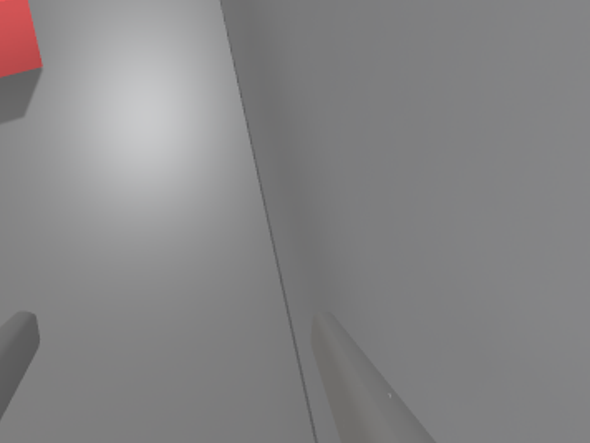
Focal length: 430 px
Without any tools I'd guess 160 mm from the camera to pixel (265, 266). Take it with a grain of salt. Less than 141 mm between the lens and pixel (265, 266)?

No.

